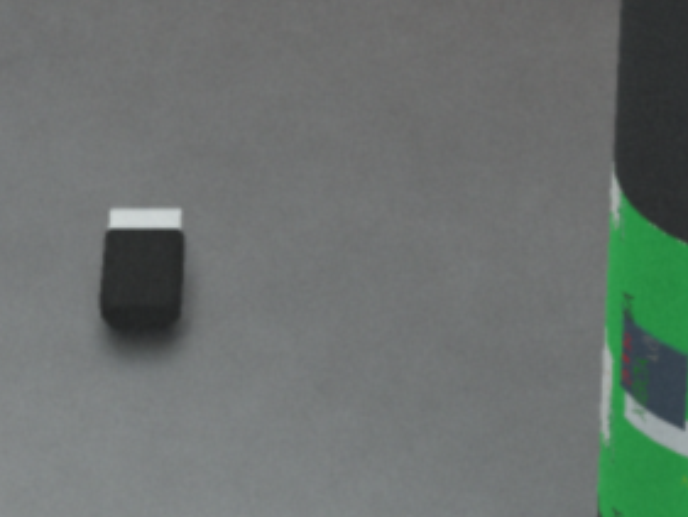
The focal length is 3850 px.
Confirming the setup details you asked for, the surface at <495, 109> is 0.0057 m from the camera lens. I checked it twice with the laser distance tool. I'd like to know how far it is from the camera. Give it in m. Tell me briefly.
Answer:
That 0.0057 m doesn't fit this picture. I'd estimate 1.326 m.
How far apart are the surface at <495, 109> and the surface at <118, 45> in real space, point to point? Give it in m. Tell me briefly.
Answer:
approx 0.138 m
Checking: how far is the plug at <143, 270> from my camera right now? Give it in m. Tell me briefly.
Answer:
Somewhere near 1.229 m.
